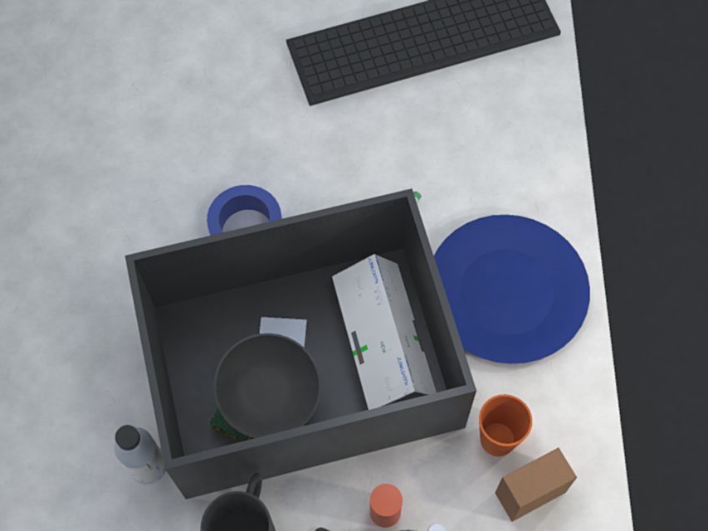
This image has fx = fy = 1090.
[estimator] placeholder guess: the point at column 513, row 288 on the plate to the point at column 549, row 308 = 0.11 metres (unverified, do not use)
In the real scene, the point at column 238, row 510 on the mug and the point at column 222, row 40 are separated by 0.78 metres, point to point.
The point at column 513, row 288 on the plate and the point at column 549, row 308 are 0.06 metres apart.
